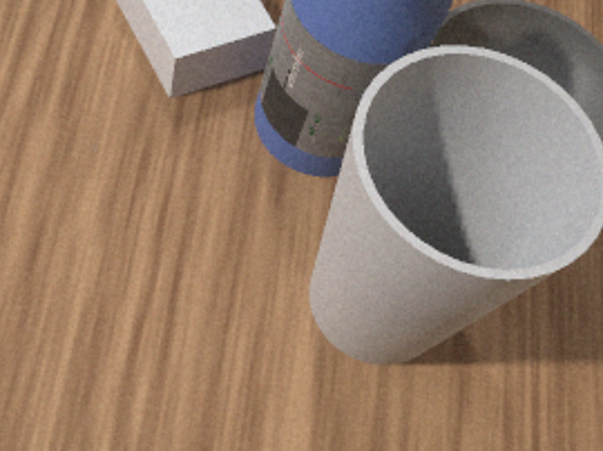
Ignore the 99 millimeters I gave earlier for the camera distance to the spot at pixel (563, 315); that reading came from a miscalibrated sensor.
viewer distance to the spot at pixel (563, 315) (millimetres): 368
